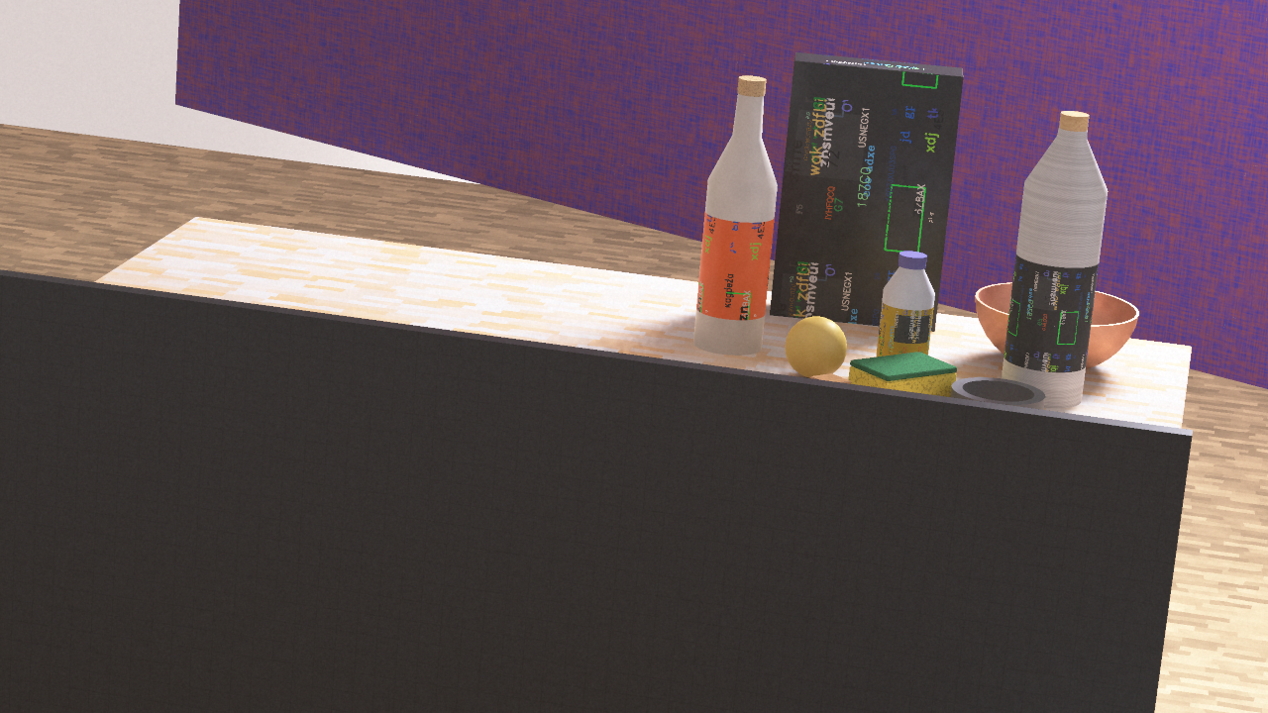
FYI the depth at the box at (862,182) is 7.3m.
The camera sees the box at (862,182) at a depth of 7.3m.
